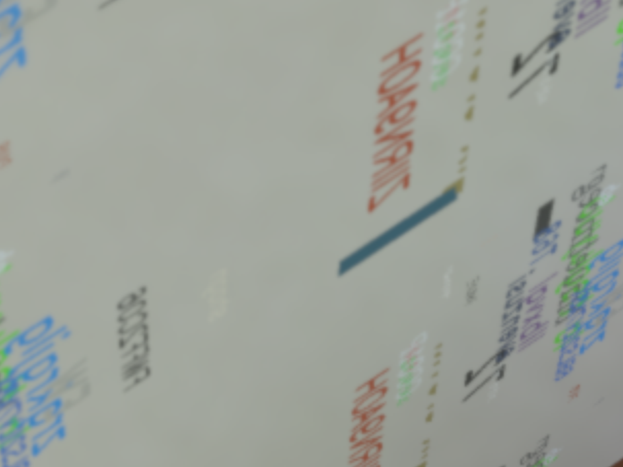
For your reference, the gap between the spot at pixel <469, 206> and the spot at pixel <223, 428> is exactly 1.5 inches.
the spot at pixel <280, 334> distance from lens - 15.7 inches
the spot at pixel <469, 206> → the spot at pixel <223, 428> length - 1.5 inches
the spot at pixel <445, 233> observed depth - 16 inches
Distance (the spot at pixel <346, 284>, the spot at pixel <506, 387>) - 2.9 inches
